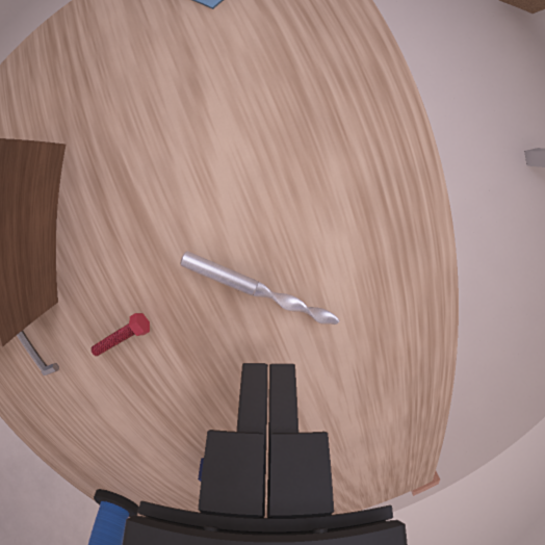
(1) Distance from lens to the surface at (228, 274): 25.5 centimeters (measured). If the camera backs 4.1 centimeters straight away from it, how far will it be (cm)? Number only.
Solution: 29.6
